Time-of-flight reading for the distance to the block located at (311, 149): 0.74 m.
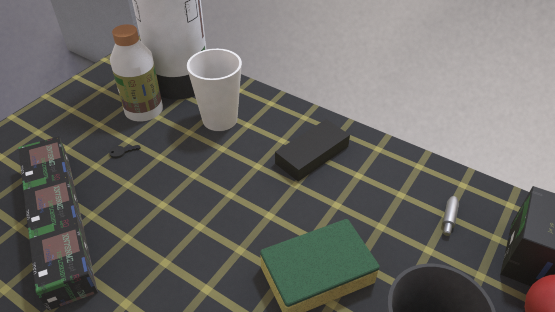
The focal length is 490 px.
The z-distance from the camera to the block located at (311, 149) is 0.74 m.
